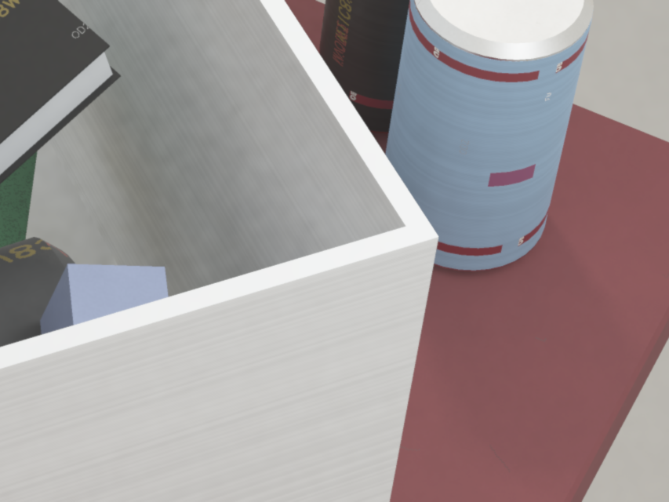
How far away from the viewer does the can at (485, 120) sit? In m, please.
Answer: 0.993 m
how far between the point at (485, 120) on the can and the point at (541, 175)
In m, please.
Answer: 0.046 m
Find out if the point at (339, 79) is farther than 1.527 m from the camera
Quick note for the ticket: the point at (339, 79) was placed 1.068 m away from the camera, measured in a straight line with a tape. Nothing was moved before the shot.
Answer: No
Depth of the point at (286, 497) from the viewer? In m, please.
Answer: 0.82 m
